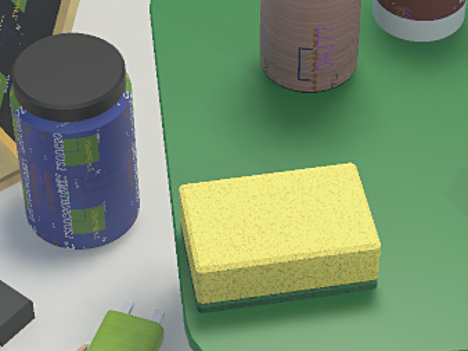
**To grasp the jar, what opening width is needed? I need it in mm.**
My estimate is 77 millimetres.

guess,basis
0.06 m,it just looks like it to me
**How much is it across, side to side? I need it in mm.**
77 millimetres, roughly.

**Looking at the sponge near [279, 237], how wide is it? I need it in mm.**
62 millimetres, roughly.

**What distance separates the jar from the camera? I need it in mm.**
Maybe 1034 millimetres.

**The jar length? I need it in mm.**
Roughly 150 millimetres.

